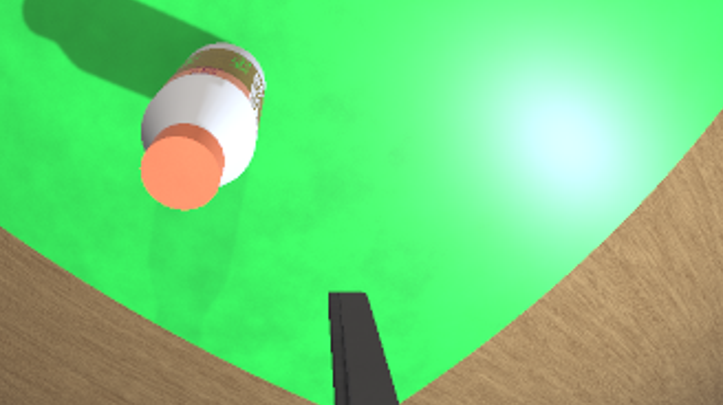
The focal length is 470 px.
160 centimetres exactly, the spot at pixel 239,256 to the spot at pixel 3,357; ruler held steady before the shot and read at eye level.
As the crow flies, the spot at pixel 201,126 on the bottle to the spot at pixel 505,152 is 21 centimetres.
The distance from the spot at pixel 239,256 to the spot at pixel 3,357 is 160 centimetres.
